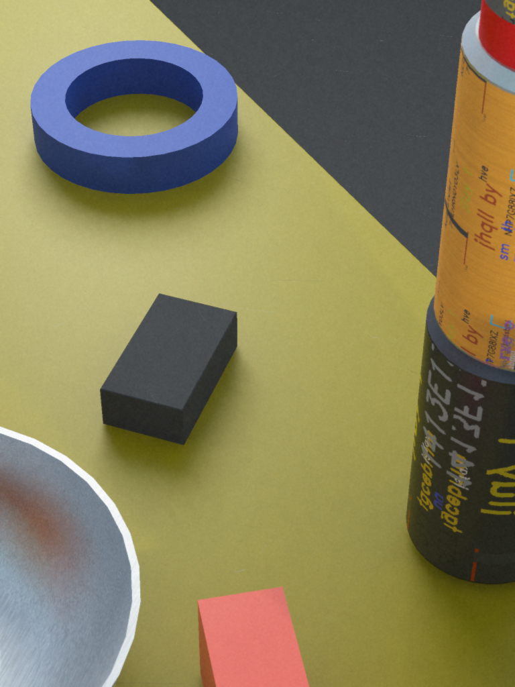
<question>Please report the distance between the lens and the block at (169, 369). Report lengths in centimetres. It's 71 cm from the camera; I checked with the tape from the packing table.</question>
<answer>71 cm</answer>
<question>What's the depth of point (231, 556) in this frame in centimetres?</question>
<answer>66 cm</answer>
